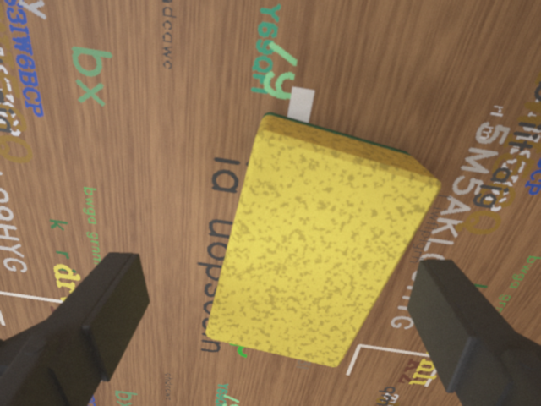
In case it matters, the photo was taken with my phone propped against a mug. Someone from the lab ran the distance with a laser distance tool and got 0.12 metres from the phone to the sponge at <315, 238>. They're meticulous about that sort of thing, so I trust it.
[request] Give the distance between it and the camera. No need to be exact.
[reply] The range from the camera to the sponge at <315, 238> is 0.12 metres.
